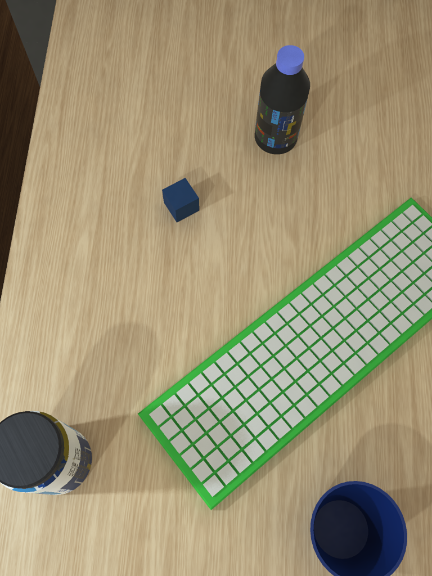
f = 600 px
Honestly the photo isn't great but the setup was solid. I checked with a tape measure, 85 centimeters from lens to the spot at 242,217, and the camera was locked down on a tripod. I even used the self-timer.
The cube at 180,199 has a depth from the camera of 81.7 centimeters.
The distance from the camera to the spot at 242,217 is 85 centimeters.
